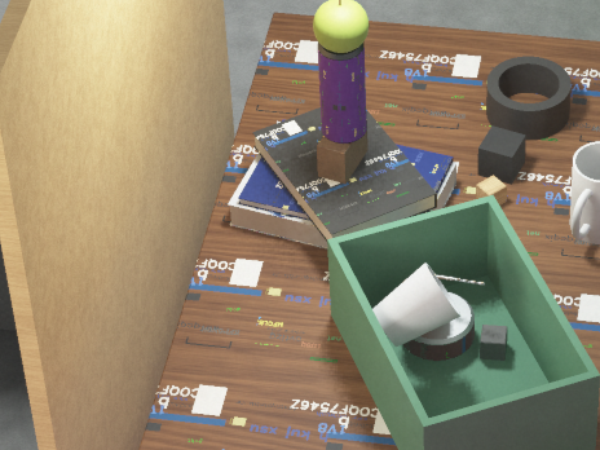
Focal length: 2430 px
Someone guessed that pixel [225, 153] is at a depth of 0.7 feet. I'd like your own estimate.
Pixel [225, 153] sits 11 feet from the camera.
